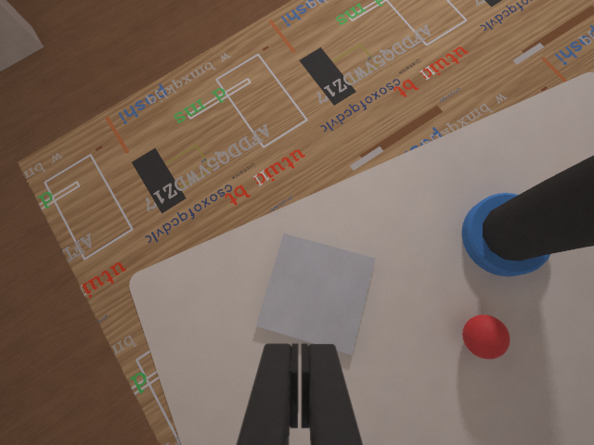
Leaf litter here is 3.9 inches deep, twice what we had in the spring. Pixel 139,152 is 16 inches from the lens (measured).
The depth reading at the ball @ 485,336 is 12.3 inches.
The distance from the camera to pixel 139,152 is 16 inches.
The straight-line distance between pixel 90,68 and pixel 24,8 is 12.7 inches.
